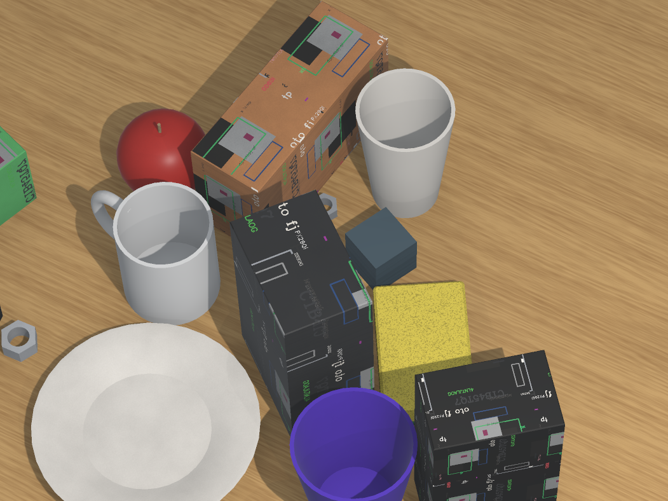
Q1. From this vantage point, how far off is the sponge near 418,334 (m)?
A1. 2 m

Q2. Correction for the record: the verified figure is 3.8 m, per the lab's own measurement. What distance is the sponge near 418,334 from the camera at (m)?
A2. 3.8 m

